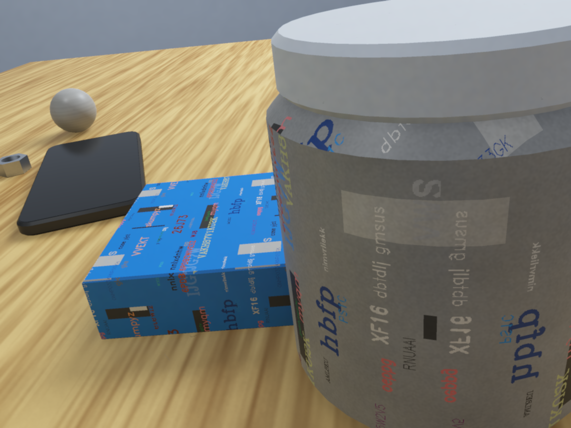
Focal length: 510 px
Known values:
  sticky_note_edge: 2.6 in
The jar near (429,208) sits 3.9 in from the camera.
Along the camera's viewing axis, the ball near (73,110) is 16.6 in out.
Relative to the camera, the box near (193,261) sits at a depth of 7.1 in.
